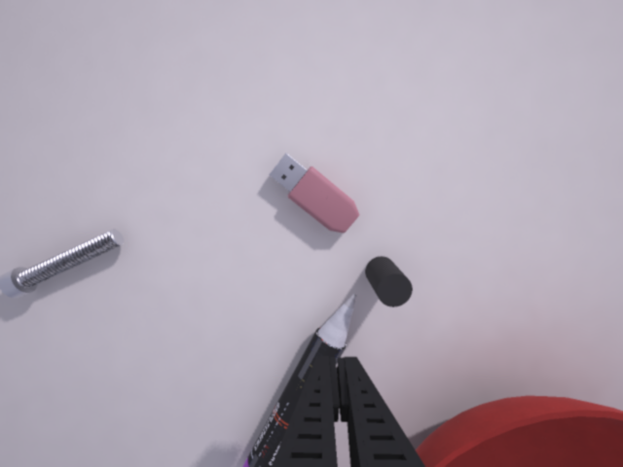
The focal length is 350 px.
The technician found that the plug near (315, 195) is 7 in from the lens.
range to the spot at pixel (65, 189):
7 in
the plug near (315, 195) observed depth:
7 in
